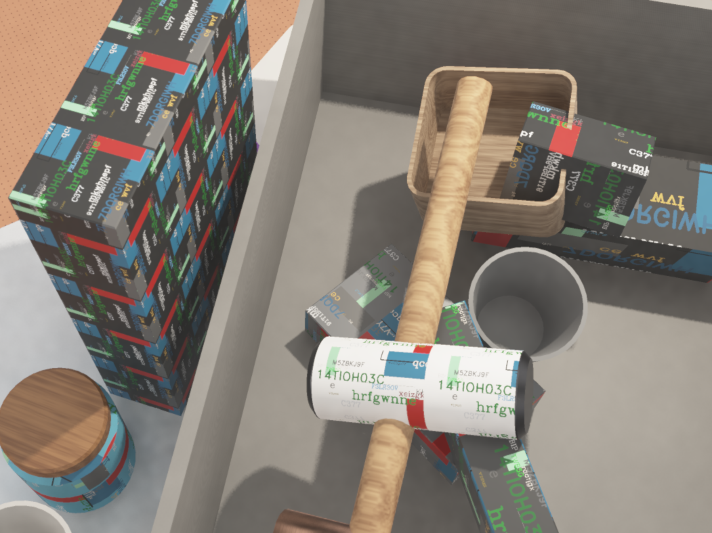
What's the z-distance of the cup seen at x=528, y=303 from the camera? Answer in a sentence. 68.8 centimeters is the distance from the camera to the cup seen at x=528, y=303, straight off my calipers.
That's 68.8 centimeters.
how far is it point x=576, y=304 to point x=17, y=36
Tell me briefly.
Straight line: 135.4 centimeters.
